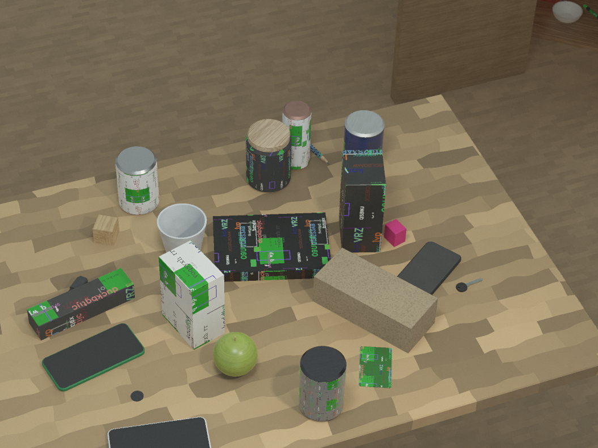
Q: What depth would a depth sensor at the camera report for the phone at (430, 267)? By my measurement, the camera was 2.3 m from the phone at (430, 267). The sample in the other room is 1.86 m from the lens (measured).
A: 2.3 m.
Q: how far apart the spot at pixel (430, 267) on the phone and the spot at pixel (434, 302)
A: 0.12 m.
